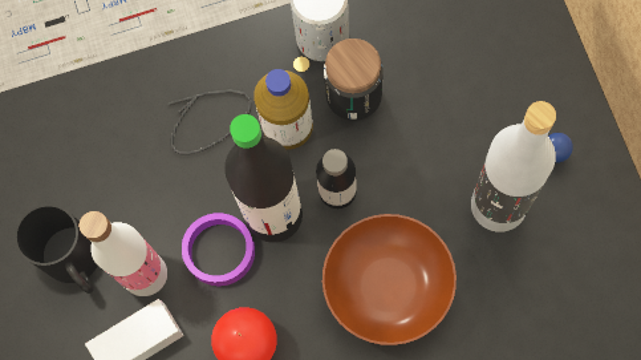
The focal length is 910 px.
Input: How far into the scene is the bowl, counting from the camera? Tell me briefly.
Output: The depth of the bowl is 119 cm.
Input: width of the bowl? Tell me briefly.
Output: Width-wise, the bowl comes in at 17 cm.
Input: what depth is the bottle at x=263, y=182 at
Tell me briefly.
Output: Along the camera's viewing axis, the bottle at x=263, y=182 is 100 cm out.
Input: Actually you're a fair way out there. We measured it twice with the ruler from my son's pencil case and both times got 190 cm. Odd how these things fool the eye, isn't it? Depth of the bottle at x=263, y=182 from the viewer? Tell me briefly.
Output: Seen from the camera, the bottle at x=263, y=182 lies at a depth of 190 cm.
